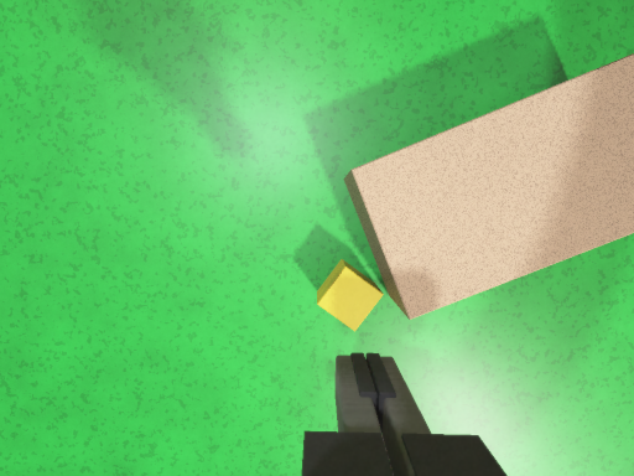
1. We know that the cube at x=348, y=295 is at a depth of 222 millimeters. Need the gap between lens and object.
According to the information above, 222 millimeters.
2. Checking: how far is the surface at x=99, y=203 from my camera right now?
That's 253 millimeters.
